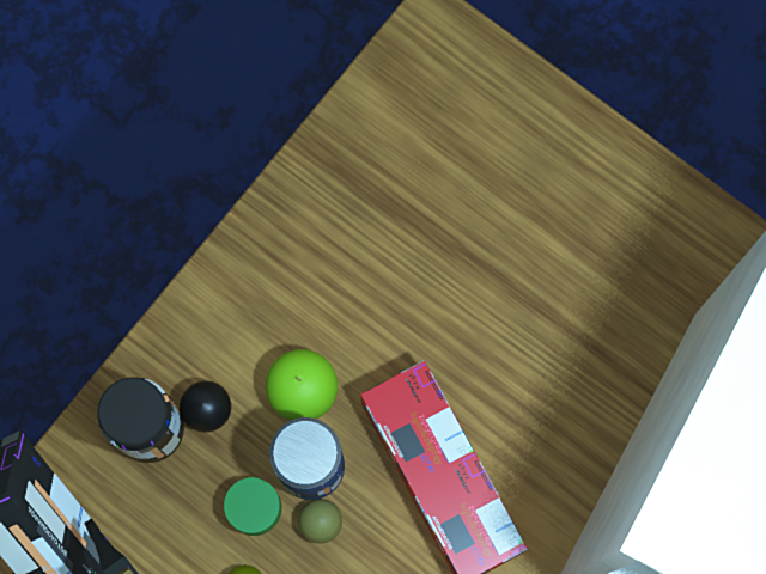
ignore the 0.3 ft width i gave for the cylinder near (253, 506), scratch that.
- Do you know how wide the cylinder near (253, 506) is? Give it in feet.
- 0.2 ft.
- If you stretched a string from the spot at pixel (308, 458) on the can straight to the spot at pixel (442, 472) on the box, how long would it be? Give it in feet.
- 0.4 ft.
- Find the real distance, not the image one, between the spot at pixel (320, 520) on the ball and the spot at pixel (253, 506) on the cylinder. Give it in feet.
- 0.2 ft.
